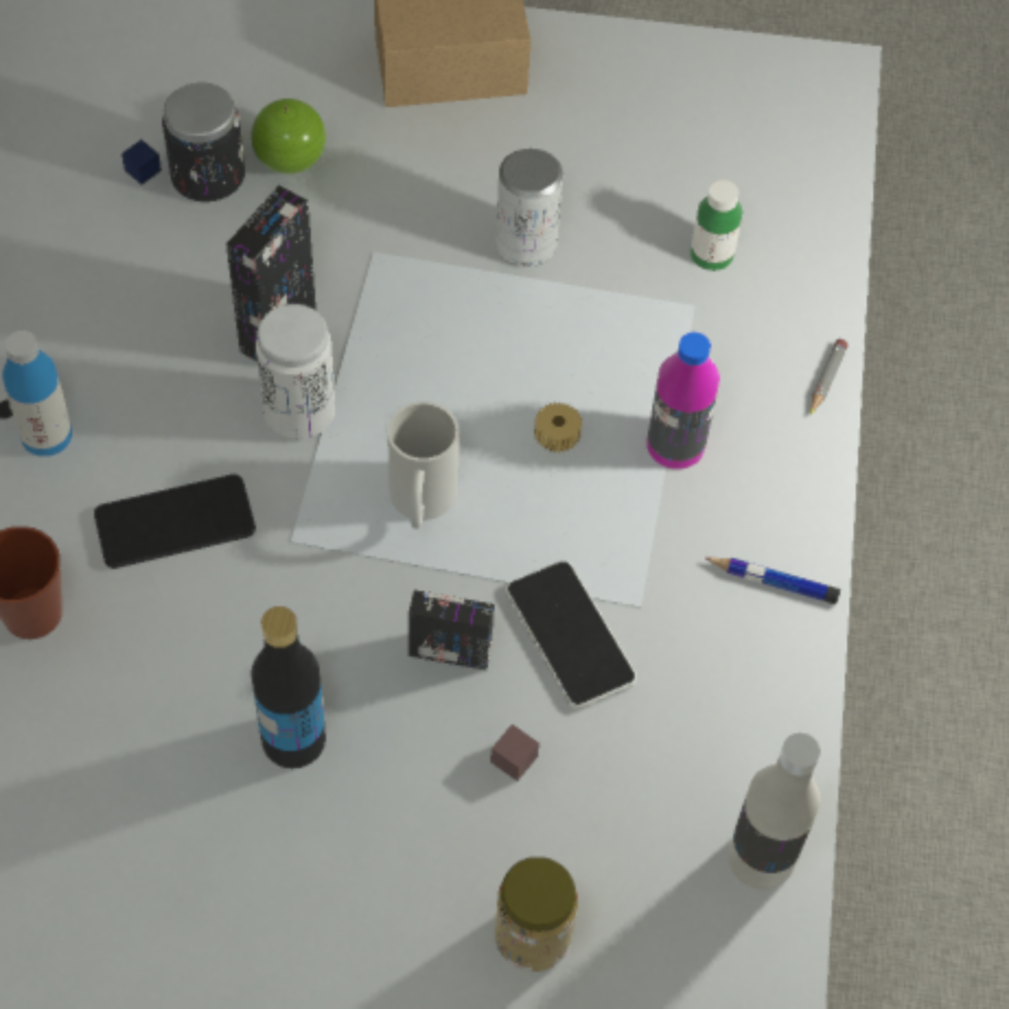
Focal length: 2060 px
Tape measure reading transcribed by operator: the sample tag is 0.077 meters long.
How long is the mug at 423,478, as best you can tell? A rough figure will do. Around 0.1 meters.
